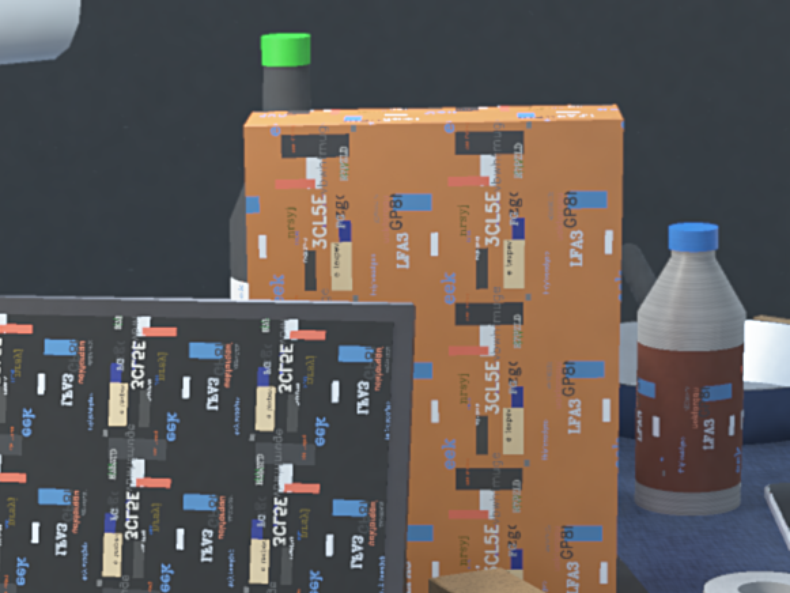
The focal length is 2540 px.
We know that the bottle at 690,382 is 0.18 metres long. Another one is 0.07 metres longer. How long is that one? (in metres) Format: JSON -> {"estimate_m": 0.25}
